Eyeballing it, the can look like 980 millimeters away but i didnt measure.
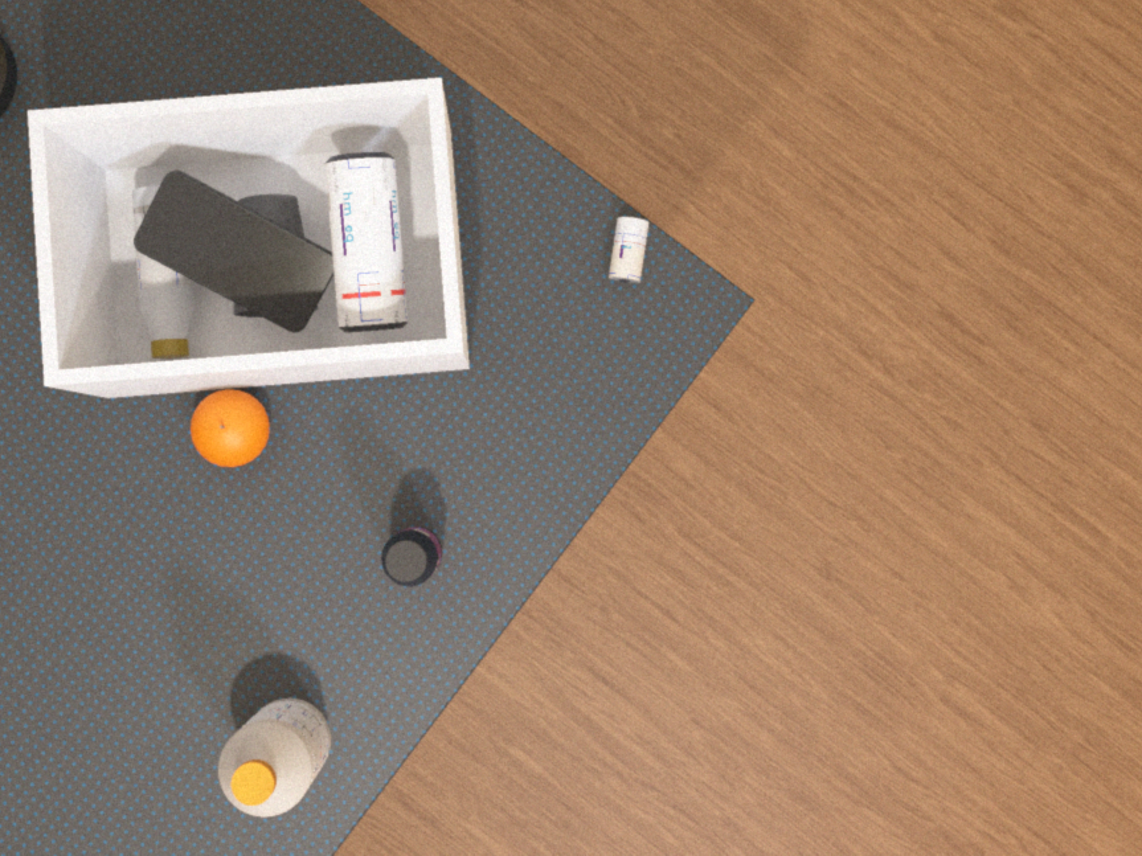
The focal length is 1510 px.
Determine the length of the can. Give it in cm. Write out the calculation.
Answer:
Distance from the camera ≈ 112.8 cm
Edges: (359, 152), (373, 330)
Size in the image = √((373 − 359)² + (330 − 152)²) = 179 px
True size = distance from the camera × size in the image / focal length = 112.8 × 179 / 1510 = 13.4 cm
